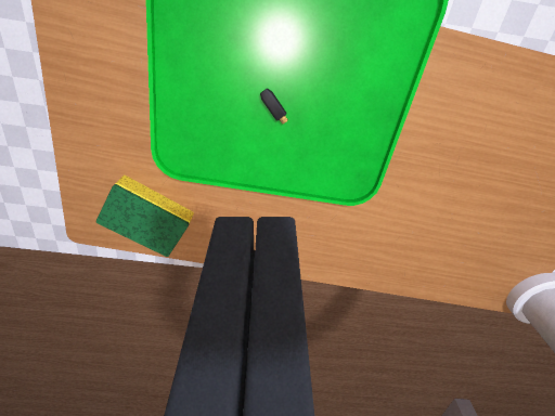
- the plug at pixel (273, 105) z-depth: 33.9 cm
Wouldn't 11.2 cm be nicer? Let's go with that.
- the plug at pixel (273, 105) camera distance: 33.9 cm
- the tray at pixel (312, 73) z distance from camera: 33 cm
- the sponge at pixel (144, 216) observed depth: 38.5 cm
